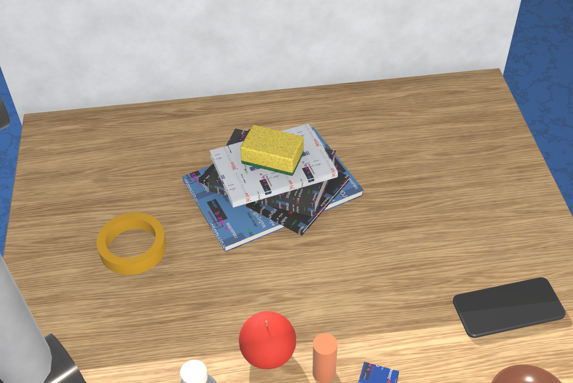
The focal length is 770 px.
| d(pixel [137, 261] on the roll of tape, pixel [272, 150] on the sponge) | 26.4 cm |
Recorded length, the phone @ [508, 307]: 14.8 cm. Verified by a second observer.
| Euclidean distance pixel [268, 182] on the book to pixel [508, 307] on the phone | 39.9 cm |
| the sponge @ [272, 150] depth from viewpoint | 119.2 cm |
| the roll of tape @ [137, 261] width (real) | 10.2 cm |
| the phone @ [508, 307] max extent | 14.8 cm |
